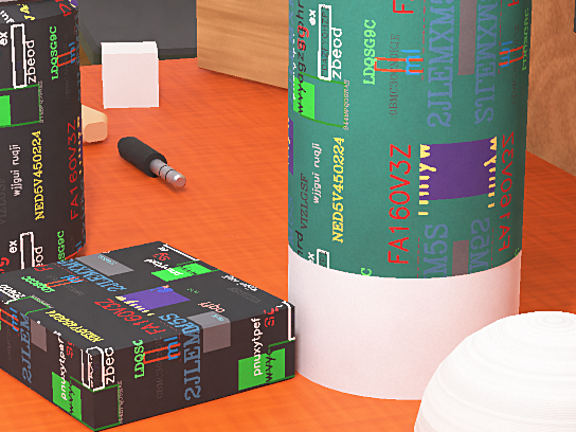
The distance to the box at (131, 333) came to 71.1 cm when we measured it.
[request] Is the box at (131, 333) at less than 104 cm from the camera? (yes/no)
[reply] yes
